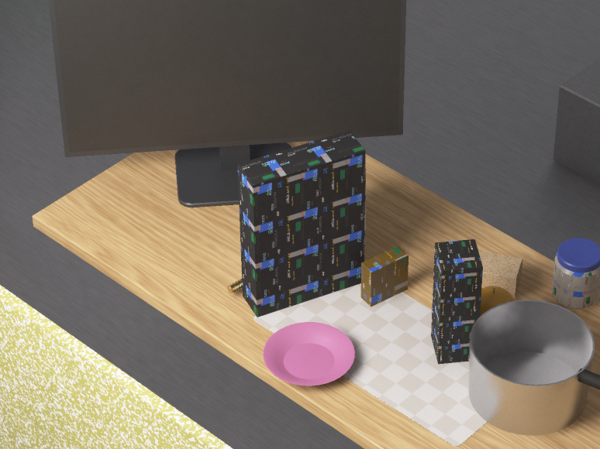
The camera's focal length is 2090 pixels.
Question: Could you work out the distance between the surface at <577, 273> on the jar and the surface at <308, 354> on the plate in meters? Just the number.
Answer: 0.47

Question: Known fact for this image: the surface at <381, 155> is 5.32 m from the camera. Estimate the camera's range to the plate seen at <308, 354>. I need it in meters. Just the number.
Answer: 3.5

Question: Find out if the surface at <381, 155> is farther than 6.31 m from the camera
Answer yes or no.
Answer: No

